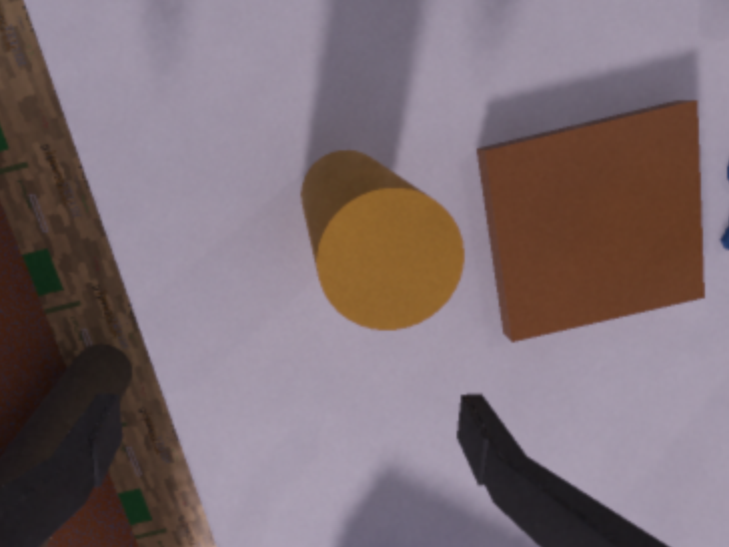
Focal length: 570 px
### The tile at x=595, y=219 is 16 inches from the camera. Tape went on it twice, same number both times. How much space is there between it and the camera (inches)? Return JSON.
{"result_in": 16}

